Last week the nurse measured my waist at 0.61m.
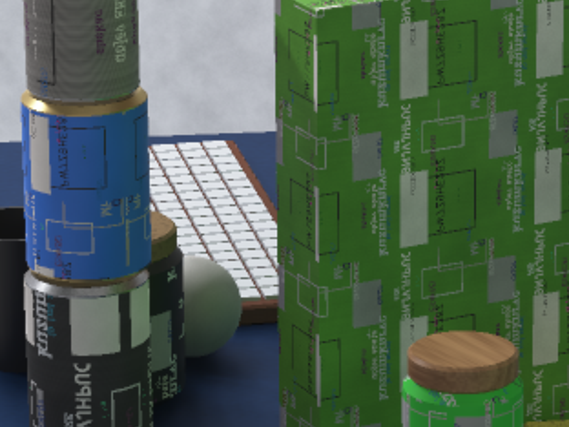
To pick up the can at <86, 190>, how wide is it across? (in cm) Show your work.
Distance: about 222.2 cm
Opposite edges: (25, 189), (149, 185)
Apparent size = sqrt((149 - 25)^2 + (189 - 185)^2) = 124 px
Focal length: about 3800 px
Actual size = distance * apparent size / focal length = 222.2 * 124 / 3800 = 7.3 cm
